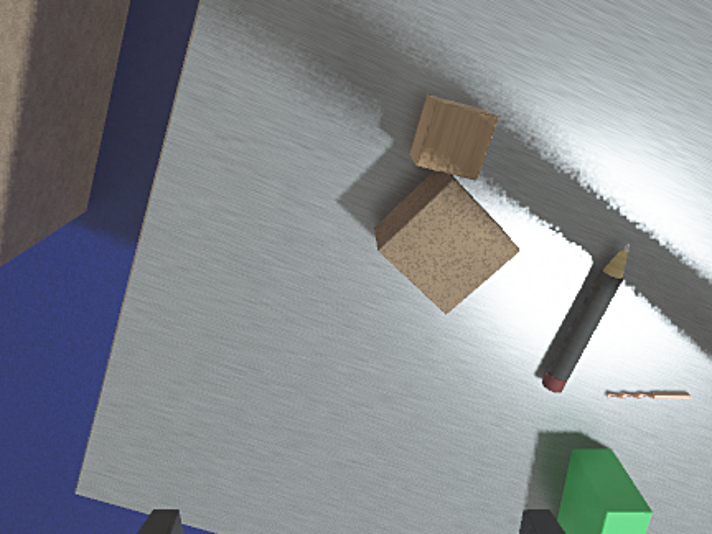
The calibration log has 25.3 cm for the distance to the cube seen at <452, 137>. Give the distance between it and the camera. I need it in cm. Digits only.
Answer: 25.3
